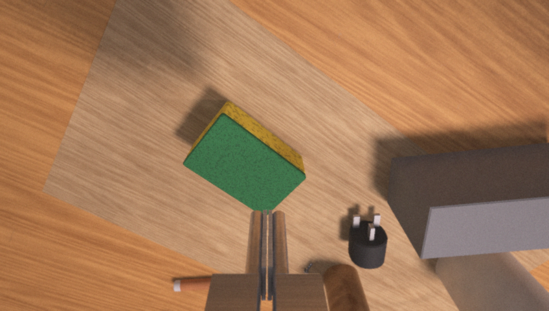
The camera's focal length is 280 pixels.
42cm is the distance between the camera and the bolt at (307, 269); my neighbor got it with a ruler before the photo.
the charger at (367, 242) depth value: 34.7cm.
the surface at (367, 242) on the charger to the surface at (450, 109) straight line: 18.2cm.
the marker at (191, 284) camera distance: 42.4cm.
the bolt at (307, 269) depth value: 42cm.
